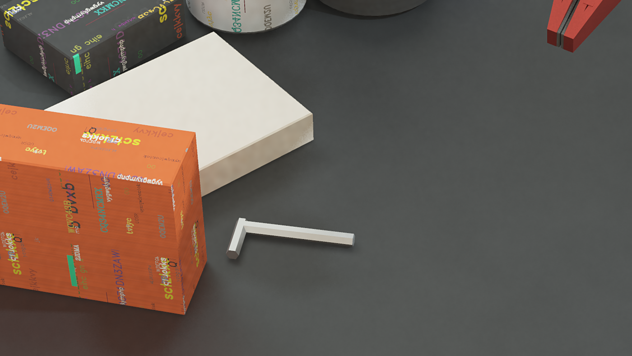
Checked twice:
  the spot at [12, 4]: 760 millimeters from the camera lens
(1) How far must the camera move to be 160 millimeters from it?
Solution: 600 millimeters.
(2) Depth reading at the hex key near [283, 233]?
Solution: 675 millimeters.
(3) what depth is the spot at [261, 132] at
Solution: 702 millimeters.
